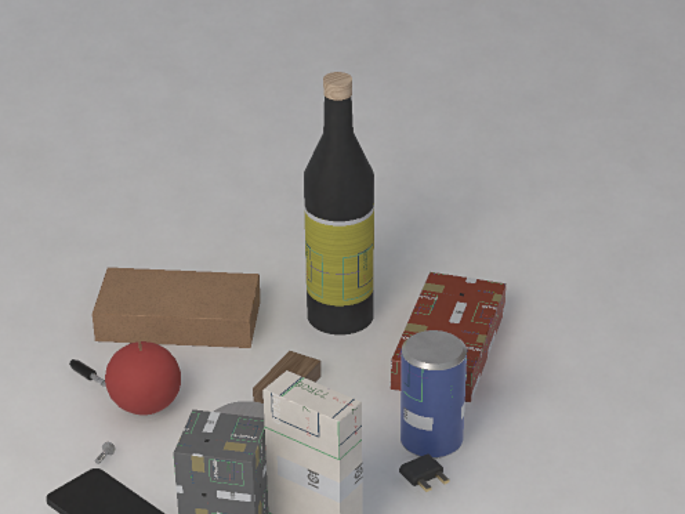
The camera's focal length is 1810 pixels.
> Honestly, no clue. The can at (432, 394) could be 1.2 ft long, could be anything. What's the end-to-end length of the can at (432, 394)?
My estimate is 0.4 ft.
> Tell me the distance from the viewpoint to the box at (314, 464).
It's about 5.6 ft away.
